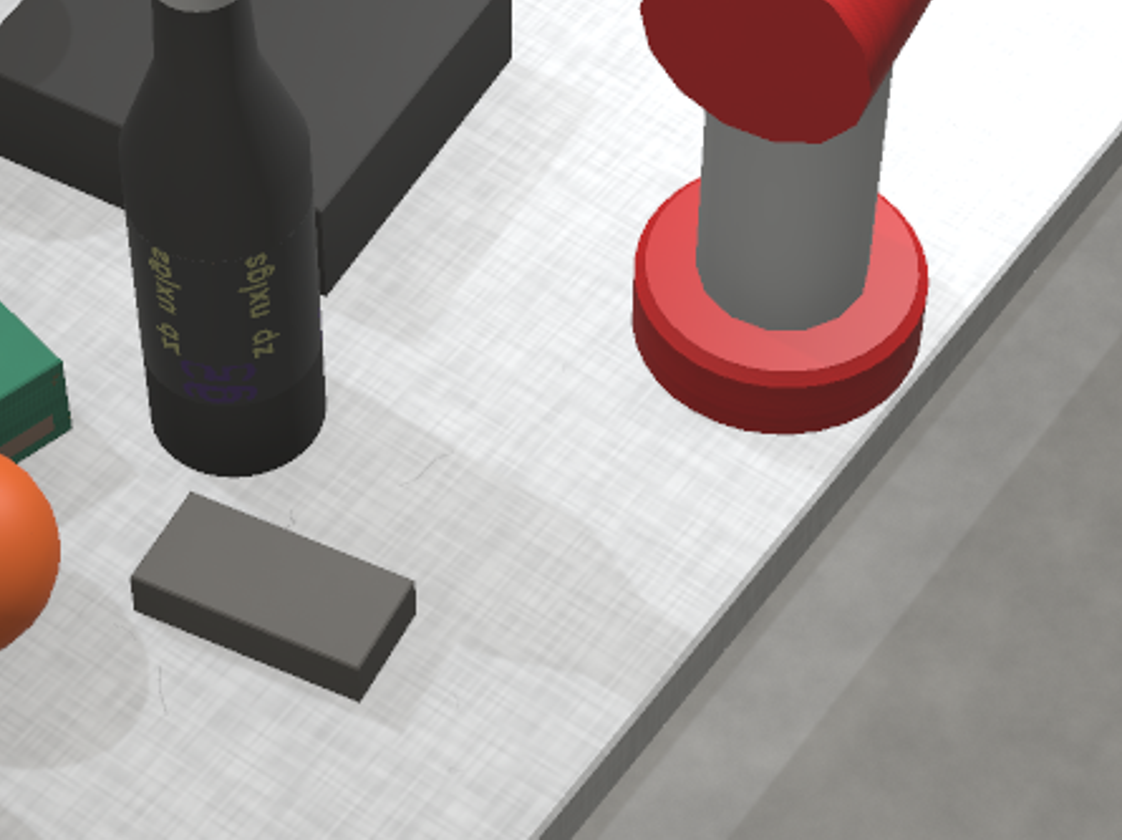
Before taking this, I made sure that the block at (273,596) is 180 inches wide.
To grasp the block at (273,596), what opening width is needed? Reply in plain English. I think there's been a mix-up: it looks like 1.7 inches, not 180 inches.
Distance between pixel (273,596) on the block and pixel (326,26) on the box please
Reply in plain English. Looks like 9.2 inches.
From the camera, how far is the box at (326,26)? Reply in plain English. About 50.9 inches.
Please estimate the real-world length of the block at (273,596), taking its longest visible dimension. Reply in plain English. Somewhere around 3.5 inches.
